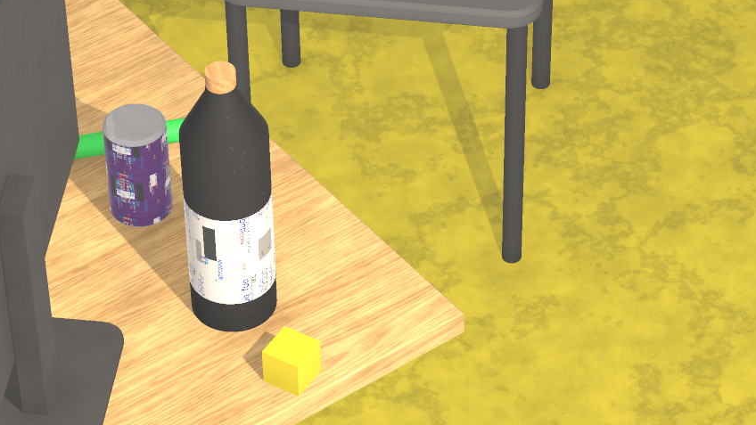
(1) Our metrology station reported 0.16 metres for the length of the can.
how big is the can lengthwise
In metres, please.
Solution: 0.16
